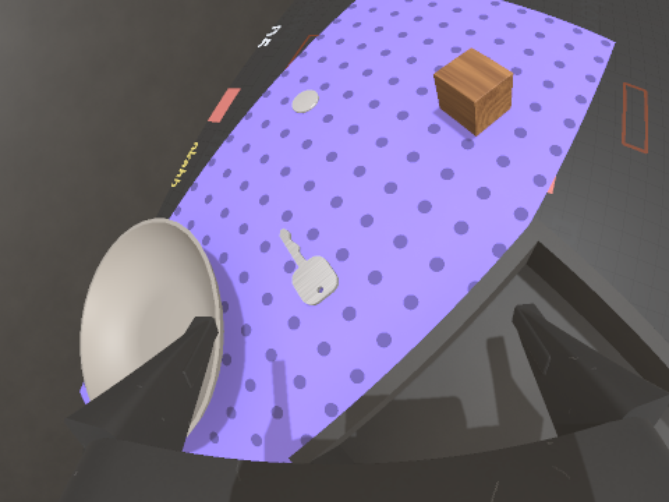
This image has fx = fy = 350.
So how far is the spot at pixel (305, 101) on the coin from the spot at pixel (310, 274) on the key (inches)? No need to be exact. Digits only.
6
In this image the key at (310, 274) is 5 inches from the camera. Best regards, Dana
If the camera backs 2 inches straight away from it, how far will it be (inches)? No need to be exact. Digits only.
7
